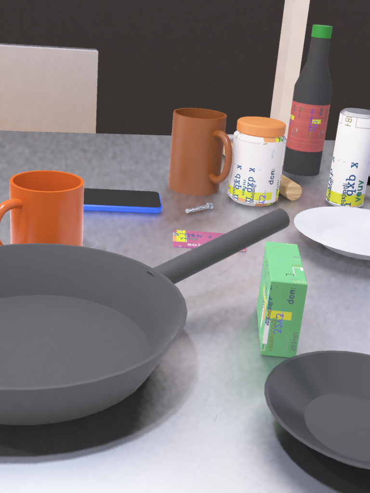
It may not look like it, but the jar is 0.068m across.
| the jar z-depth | 0.906m. |
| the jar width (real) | 0.068m. |
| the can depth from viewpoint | 0.928m. |
